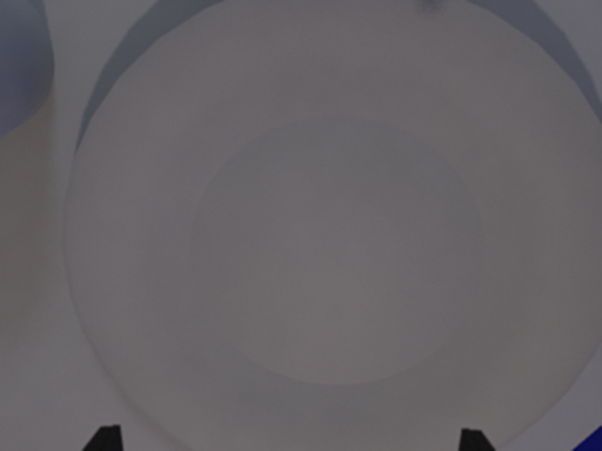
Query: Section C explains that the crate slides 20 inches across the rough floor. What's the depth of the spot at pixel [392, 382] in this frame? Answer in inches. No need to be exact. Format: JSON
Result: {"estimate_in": 10}
